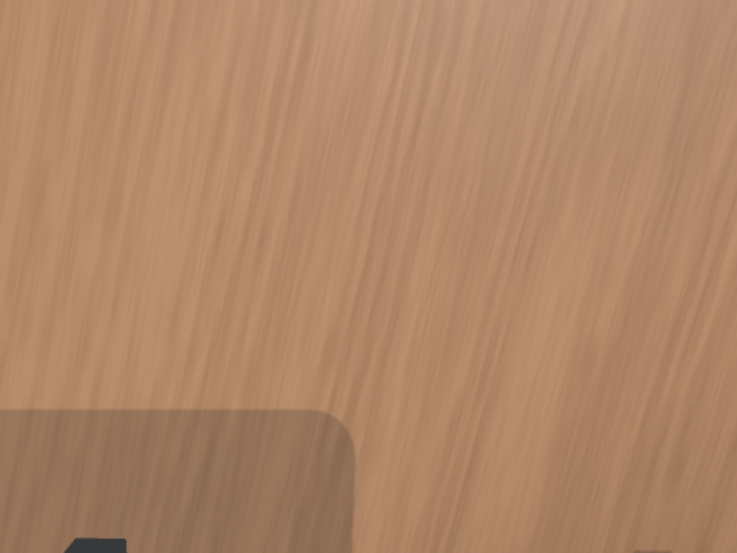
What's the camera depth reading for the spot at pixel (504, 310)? Around 13.7 cm
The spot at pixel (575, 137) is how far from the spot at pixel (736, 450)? Around 5.4 cm
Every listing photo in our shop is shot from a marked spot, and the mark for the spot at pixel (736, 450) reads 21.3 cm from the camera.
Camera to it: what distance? 21.3 cm
